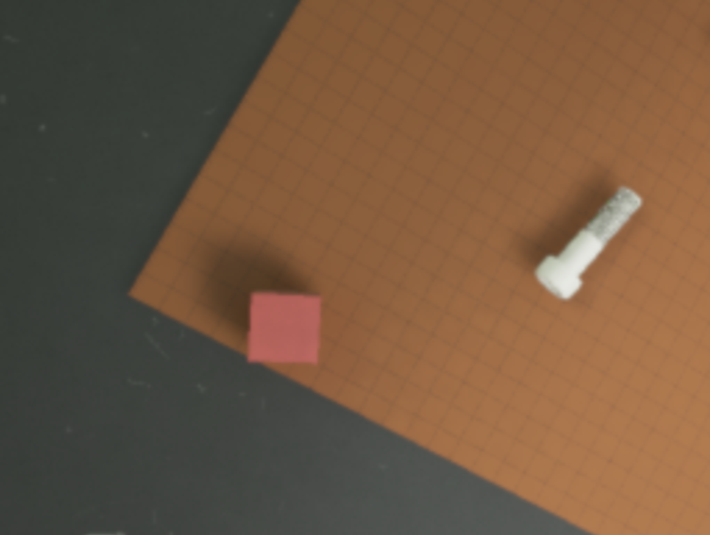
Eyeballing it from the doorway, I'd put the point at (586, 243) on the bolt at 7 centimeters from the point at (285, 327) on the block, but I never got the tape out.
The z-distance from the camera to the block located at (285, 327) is 37 centimeters.
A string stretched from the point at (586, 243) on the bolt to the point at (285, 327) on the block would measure 17 centimeters.
